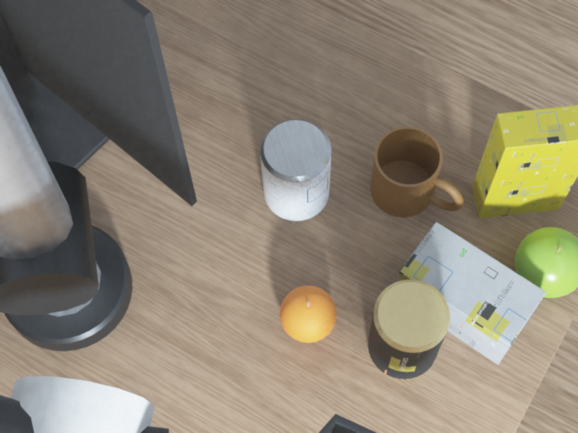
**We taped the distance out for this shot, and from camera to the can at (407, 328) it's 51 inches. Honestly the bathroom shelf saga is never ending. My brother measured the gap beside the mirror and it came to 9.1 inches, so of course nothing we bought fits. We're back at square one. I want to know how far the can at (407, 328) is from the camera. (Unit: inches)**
51 inches.

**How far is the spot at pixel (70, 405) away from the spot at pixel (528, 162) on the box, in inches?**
27.2 inches.

